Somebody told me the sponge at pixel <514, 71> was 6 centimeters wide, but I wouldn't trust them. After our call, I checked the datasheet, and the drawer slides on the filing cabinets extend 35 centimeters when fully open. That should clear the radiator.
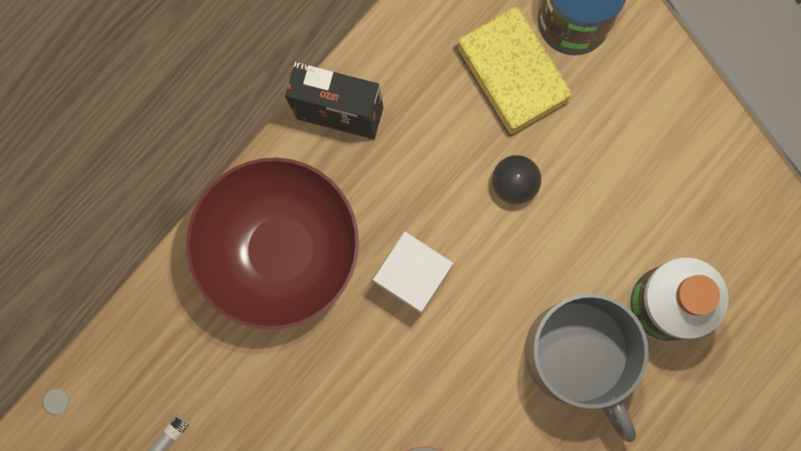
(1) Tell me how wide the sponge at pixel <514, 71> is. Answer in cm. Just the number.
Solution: 6.4
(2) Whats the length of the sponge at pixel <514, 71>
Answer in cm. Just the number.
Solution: 9.6
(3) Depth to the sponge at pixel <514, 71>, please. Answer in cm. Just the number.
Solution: 95.6
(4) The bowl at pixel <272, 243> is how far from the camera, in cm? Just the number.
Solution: 97.4
